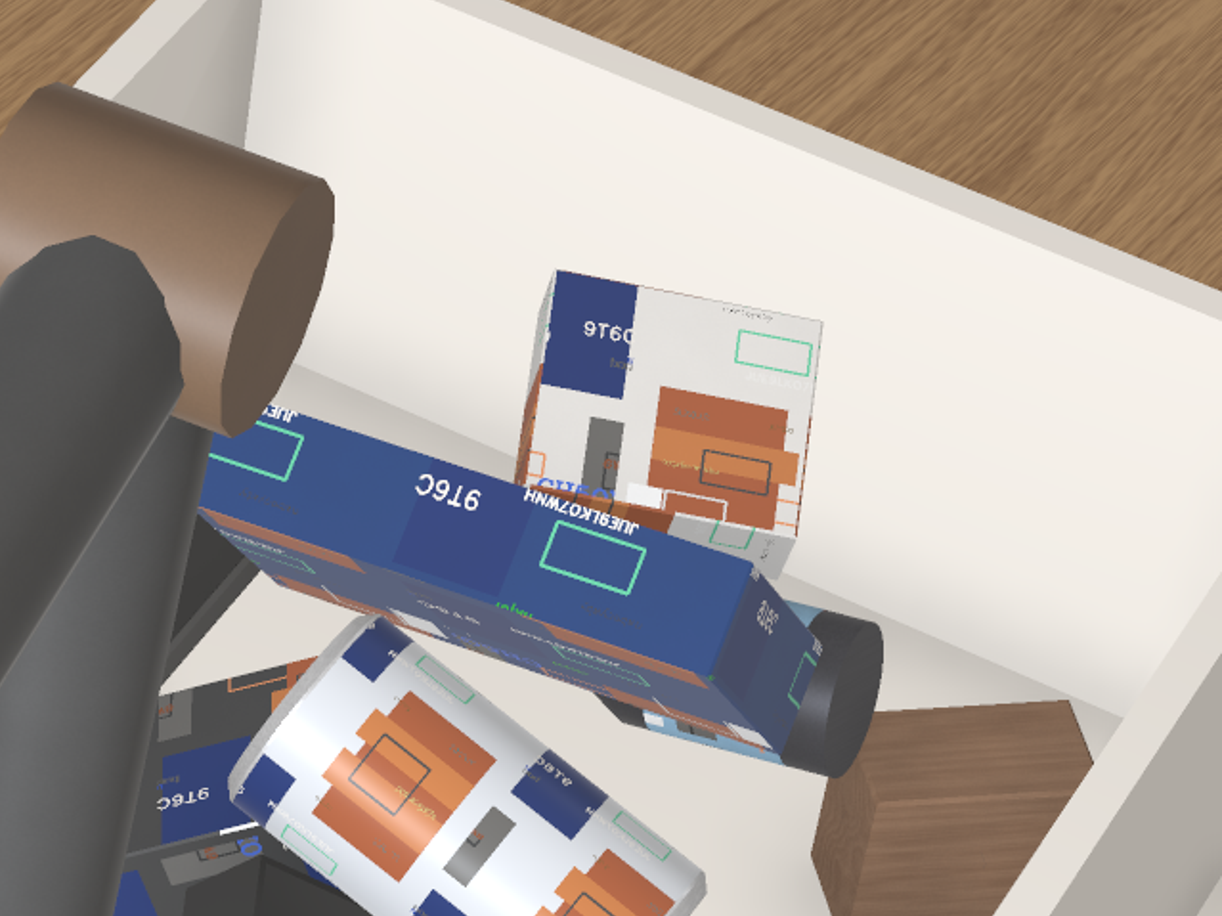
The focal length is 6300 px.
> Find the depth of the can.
around 1.7 metres
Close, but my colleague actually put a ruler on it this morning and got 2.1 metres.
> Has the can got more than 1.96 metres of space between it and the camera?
yes
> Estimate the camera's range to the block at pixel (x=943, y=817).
around 2.36 metres
